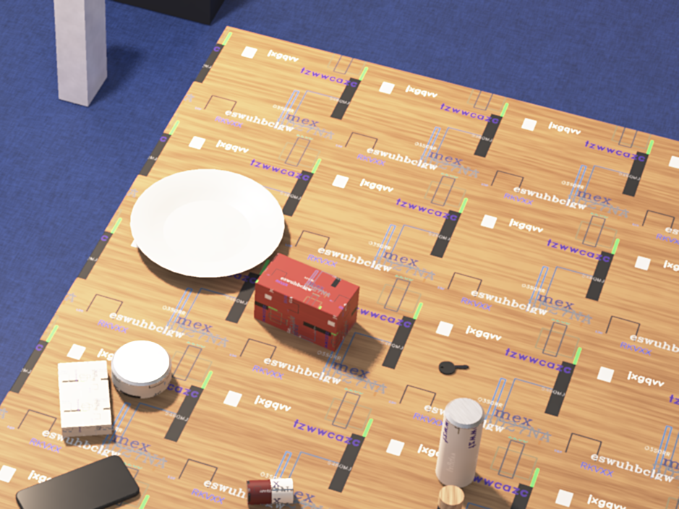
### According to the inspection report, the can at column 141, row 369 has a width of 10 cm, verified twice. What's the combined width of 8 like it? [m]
0.8 m.

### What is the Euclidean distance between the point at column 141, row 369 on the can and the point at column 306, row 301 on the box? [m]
0.31 m.

